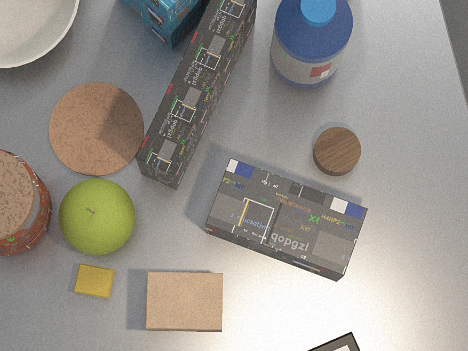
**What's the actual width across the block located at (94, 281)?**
approximately 3.4 cm

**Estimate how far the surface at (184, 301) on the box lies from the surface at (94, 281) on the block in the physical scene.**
approximately 9.5 cm

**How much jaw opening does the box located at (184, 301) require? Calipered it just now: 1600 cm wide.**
Roughly 6.7 cm. The 1600 cm figure must have the wrong number or unit.

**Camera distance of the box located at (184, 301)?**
approximately 112.6 cm

